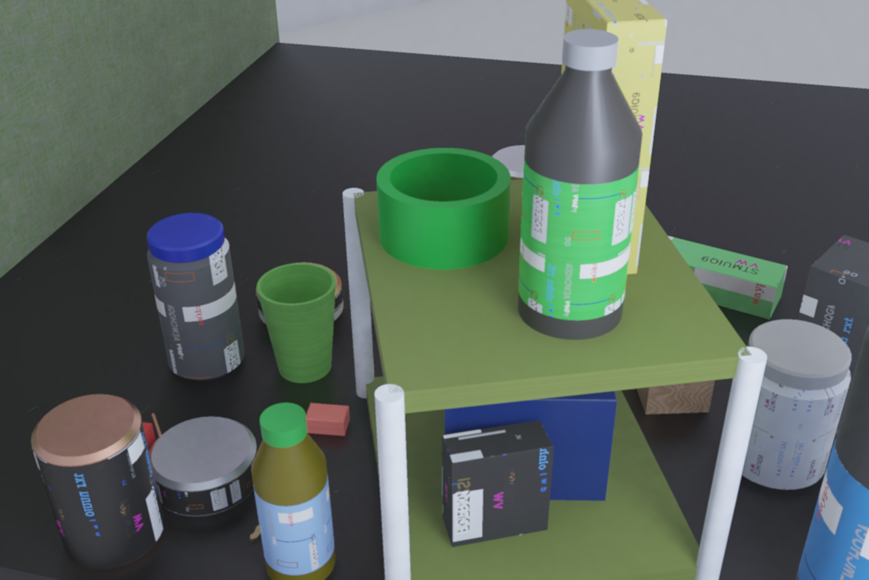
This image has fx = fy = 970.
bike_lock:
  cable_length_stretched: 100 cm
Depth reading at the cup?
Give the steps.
Actual span ≈ 5.8 cm
Edge pixels: (266, 322), (333, 322)
Apparent span = 333 - 266 = 67 px
Depth = focal length × actual span / apparent span = 970 × 5.8 / 67 = 84.0 cm
